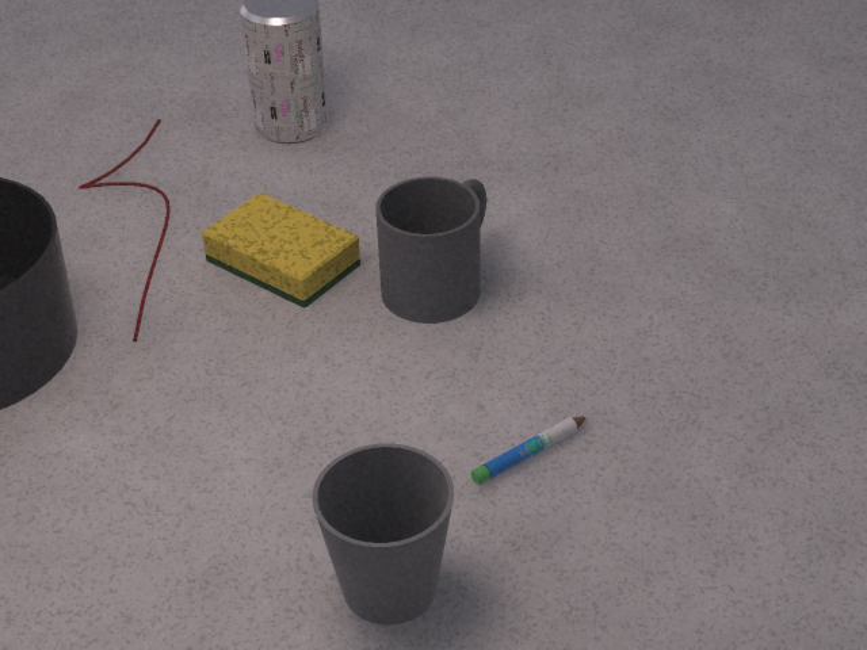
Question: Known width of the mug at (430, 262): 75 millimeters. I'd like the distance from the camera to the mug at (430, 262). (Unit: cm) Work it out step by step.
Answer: Actual size = 7.5 cm, as given
Endpoints: (378, 249), (478, 249)
Apparent size = 478 - 378 = 100 px
Focal length ≈ 1450 px
Distance from the camera = focal length · actual size / apparent size = 1450 · 7.5 / 100 = 108.8 cm
